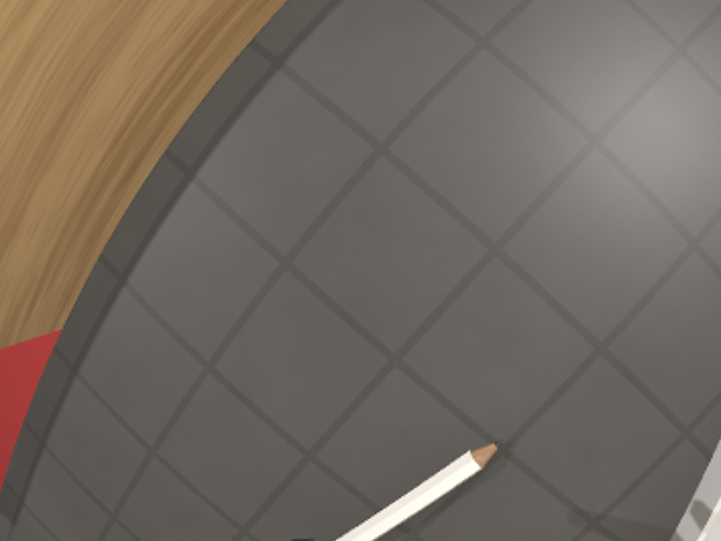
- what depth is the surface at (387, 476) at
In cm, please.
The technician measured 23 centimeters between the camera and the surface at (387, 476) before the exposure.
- 23 centimeters
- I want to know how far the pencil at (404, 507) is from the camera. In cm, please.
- About 21.9 centimeters
